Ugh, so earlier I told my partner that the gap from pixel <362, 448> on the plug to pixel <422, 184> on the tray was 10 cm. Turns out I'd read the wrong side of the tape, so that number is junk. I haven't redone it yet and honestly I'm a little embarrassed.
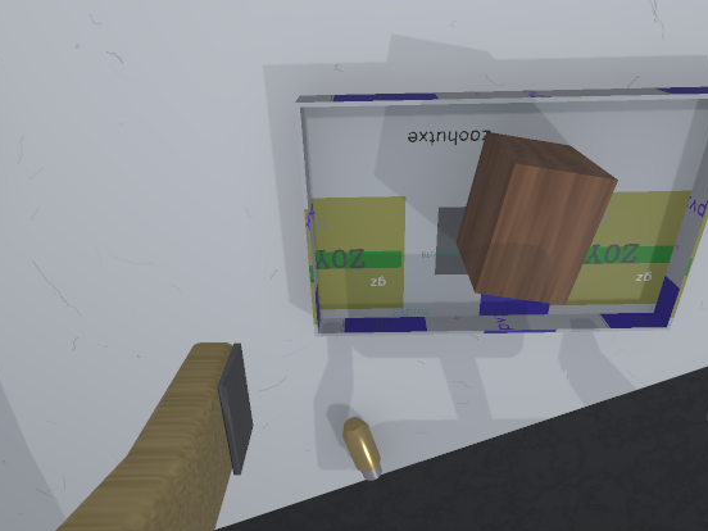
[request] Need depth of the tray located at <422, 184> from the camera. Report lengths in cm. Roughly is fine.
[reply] 26 cm
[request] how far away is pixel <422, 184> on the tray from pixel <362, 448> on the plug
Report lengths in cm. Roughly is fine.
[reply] 18 cm
